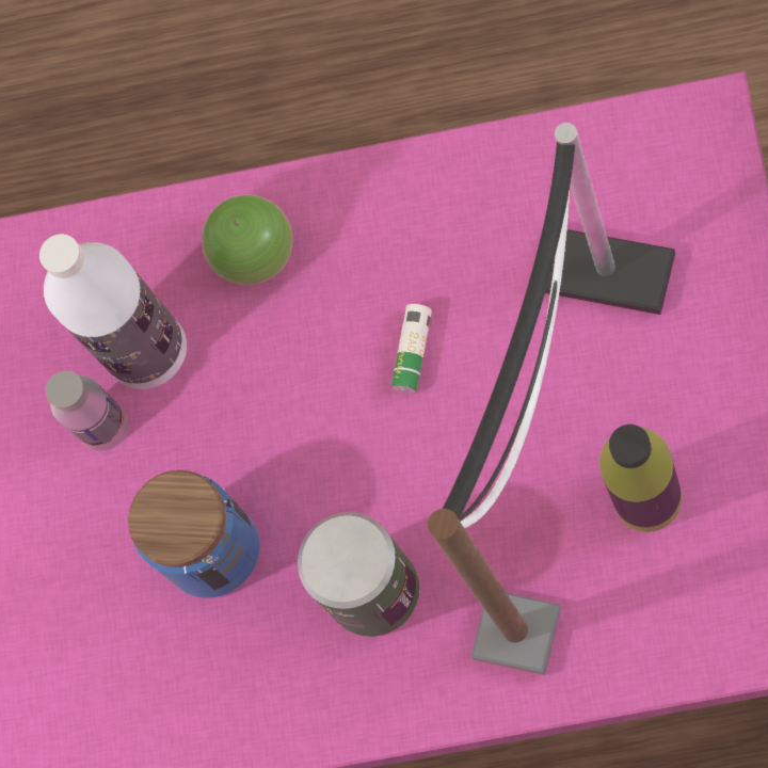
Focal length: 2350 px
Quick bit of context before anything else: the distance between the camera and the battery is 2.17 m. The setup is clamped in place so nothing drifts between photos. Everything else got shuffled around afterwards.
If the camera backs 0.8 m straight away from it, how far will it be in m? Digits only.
2.97
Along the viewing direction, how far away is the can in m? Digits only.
2
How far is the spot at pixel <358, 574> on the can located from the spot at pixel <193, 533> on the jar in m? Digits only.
0.15
